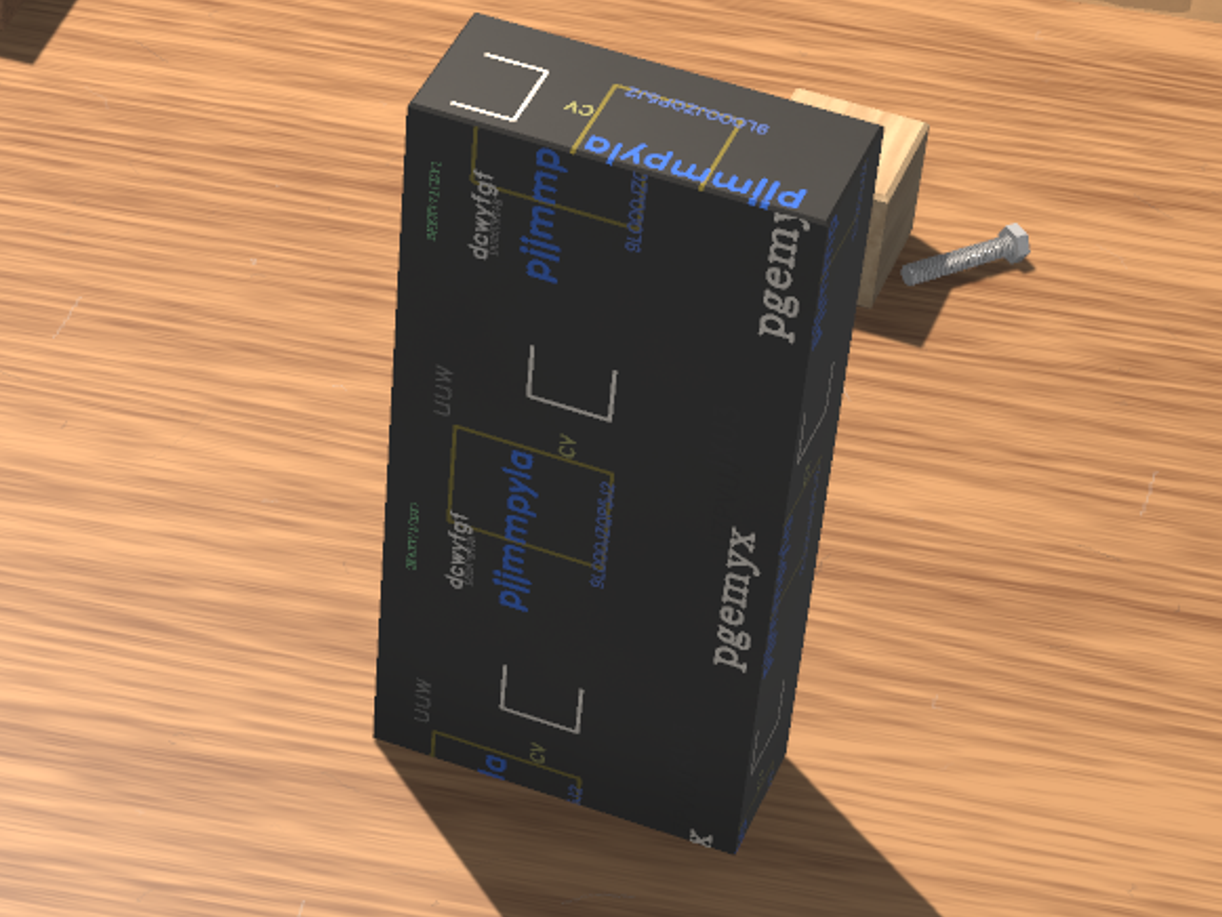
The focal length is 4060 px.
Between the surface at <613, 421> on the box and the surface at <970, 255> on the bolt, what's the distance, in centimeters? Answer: Roughly 26.1 cm.
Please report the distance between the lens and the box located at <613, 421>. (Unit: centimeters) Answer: Roughly 87.6 cm.
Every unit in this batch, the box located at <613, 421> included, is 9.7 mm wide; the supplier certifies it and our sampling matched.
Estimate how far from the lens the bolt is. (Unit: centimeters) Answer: Roughly 110.5 cm.
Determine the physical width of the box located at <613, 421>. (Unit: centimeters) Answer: 9.7 mm can't be right. It looks like about 9.7 cm.
